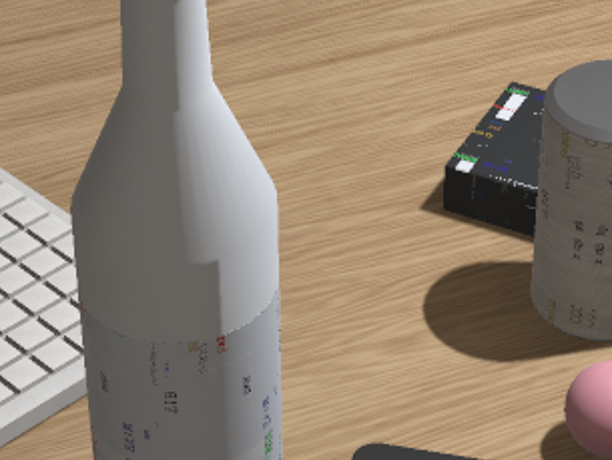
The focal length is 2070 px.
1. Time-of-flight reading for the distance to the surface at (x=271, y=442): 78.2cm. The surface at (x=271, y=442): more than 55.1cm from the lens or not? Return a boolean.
true
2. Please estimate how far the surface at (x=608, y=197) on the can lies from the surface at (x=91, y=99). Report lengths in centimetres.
32.9
